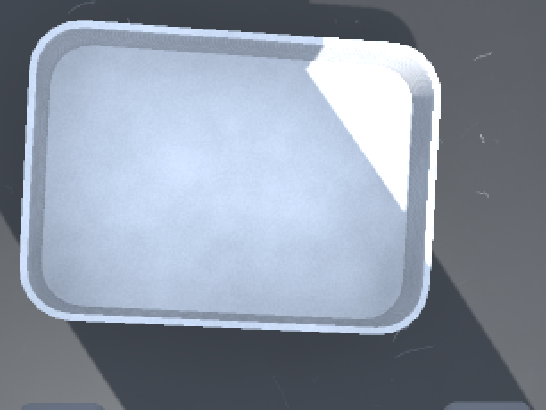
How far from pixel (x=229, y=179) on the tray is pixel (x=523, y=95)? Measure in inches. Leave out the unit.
4.4
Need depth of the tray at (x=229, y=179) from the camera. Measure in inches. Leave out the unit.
10.9
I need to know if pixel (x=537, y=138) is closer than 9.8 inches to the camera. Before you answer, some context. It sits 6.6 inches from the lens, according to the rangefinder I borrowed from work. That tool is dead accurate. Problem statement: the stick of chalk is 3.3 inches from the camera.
yes
